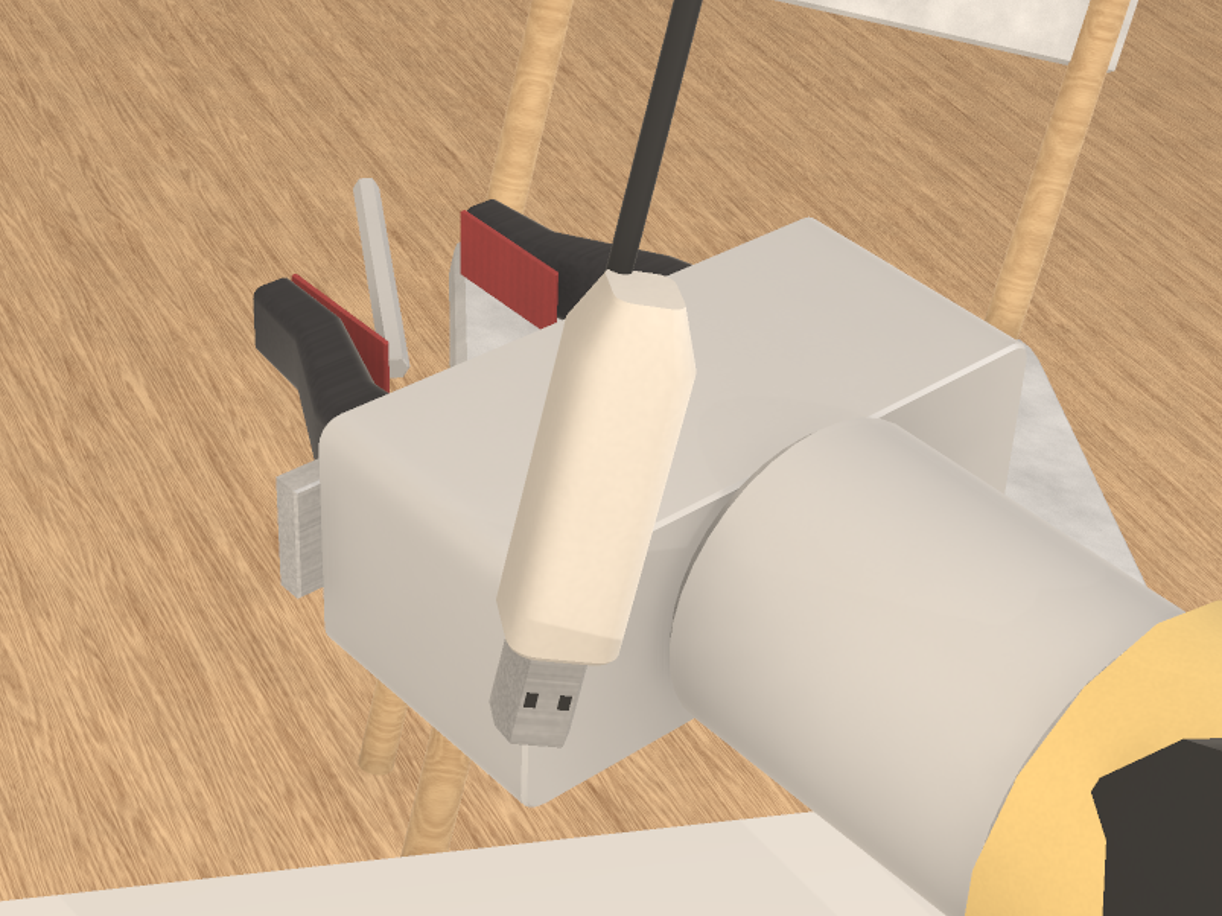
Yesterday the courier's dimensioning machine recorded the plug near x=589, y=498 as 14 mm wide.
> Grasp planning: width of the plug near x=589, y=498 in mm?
The answer is 14 mm.
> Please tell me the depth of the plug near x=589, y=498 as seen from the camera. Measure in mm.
Depth: 251 mm.
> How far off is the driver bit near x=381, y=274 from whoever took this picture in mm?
The depth is 512 mm.
